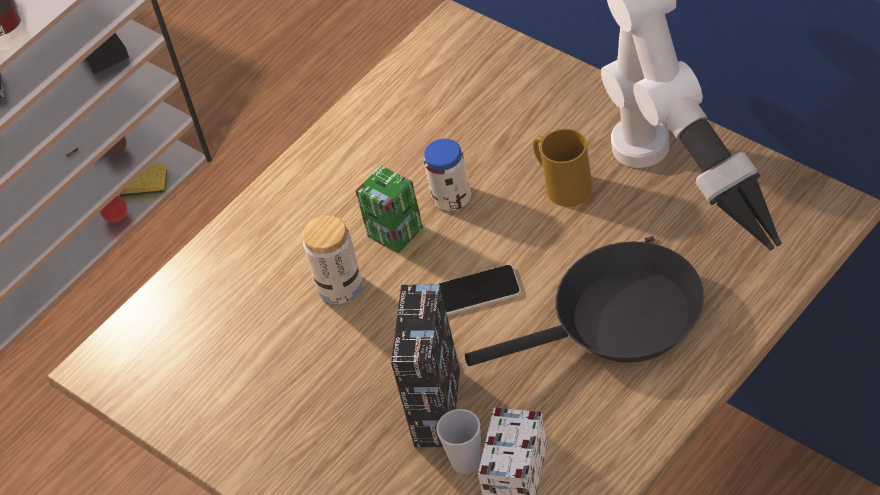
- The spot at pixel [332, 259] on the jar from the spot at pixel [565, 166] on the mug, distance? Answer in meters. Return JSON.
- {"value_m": 0.42}
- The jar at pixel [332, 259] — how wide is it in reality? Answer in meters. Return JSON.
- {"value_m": 0.08}
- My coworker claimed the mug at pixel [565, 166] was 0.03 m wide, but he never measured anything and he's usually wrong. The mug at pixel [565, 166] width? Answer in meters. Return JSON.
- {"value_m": 0.08}
